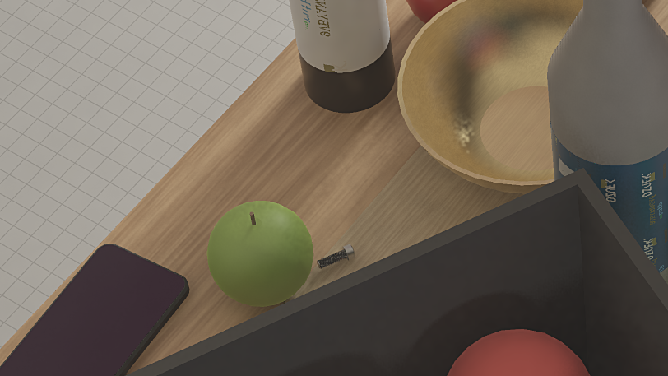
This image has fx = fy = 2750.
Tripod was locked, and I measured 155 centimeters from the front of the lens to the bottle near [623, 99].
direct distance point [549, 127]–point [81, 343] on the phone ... 34 centimeters
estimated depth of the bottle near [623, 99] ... 155 centimeters
